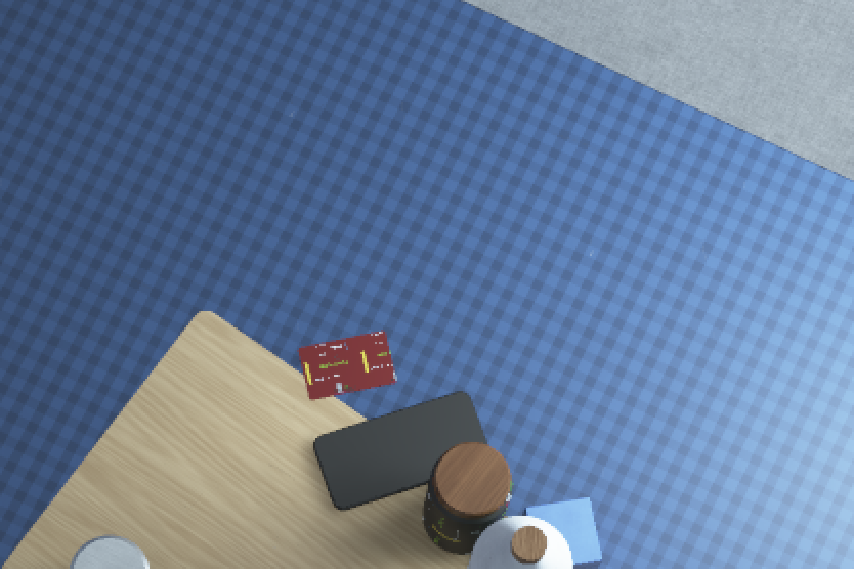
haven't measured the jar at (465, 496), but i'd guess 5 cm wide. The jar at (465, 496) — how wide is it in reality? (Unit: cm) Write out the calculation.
Depth ≈ 279.7 cm
Edge pixels: (429, 485), (505, 510)
Span in the image = √((505 - 429)² + (510 - 485)²) = 80 px
Focal length ≈ 3100 px
True span = depth · span in the image / focal length = 279.7 · 80 / 3100 = 7.2 cm
